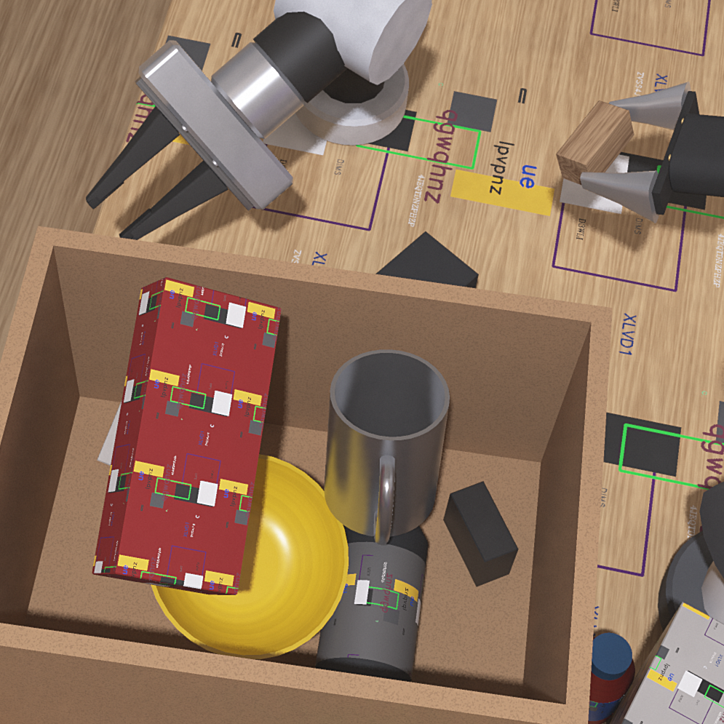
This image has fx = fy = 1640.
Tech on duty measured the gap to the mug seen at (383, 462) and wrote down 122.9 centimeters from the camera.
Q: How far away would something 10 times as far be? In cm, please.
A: That comes to 1229 centimeters.
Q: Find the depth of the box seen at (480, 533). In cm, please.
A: Depth: 140.8 centimeters.
